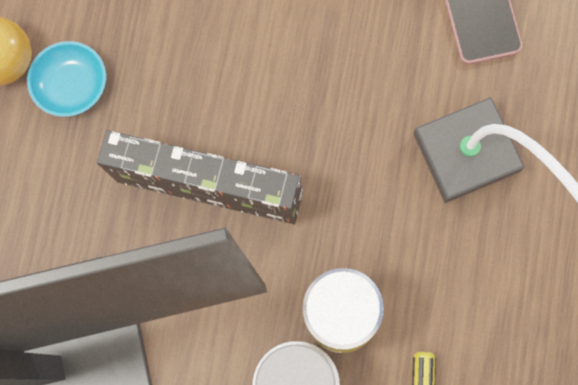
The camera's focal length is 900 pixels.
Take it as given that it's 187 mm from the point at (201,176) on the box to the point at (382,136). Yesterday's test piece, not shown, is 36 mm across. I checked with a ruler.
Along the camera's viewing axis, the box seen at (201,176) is 775 mm out.
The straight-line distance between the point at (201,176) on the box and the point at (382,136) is 187 mm.
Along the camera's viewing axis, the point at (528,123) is 851 mm out.
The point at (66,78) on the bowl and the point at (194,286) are 362 mm apart.
